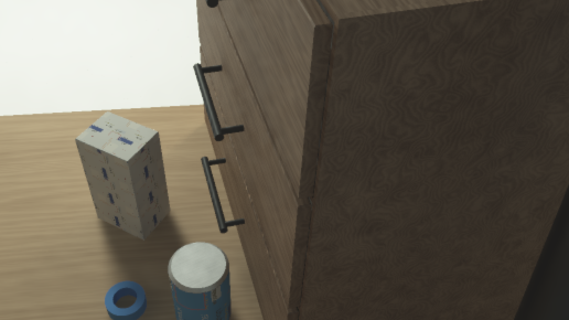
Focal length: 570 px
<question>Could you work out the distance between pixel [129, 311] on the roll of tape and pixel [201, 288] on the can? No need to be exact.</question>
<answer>Roughly 14 cm in a straight line.</answer>
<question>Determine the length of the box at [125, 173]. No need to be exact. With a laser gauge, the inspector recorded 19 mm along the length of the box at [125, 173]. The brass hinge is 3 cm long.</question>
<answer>Roughly 19 cm. The 19 mm figure must have the wrong number or unit.</answer>
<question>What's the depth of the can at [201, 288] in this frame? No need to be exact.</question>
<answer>Its depth is about 66 cm.</answer>
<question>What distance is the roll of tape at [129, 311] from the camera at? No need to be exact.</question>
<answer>It's roughly 74 cm from the lens.</answer>
